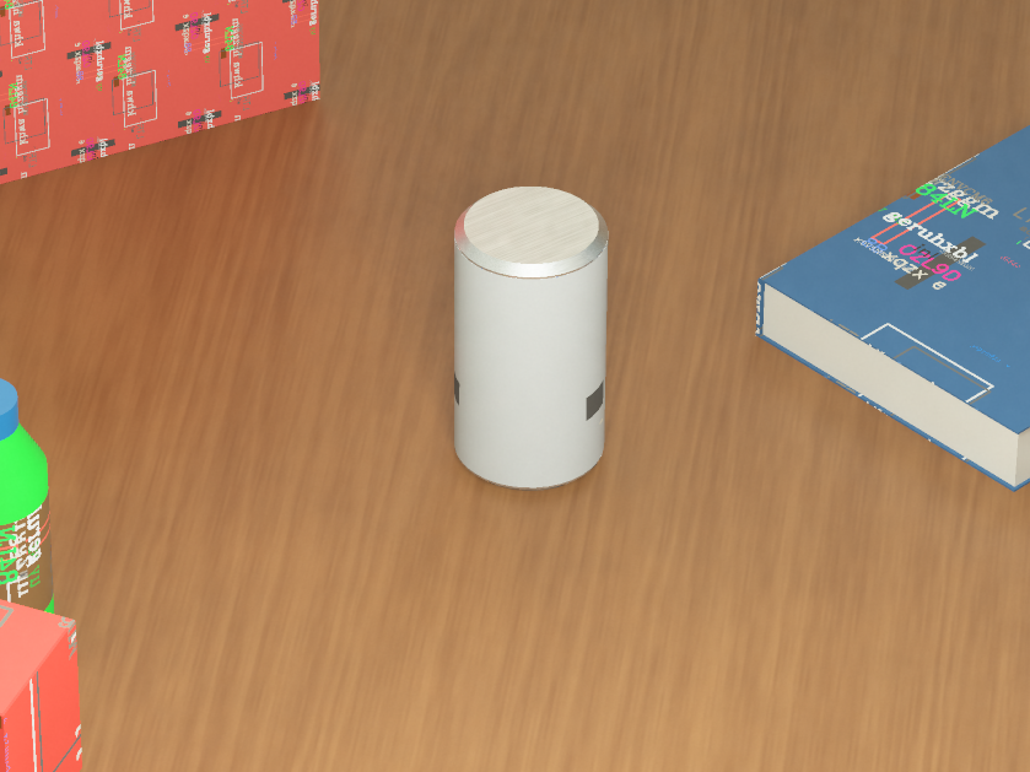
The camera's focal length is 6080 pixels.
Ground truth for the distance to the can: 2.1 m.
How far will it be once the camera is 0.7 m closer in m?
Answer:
1.4 m
